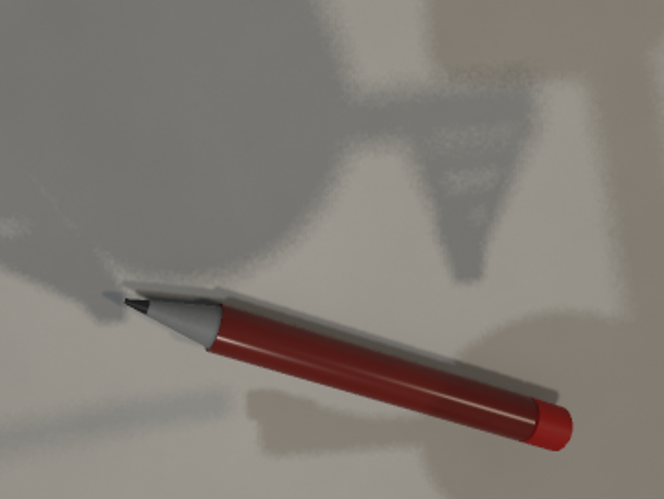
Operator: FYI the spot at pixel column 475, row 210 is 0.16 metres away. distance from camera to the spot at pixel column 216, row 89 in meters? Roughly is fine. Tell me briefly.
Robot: 0.14 metres.
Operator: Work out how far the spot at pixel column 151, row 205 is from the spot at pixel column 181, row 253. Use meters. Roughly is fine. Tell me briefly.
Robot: Straight line: 0.01 metres.
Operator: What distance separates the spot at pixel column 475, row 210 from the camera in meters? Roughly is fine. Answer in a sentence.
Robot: The answer is 0.16 metres.
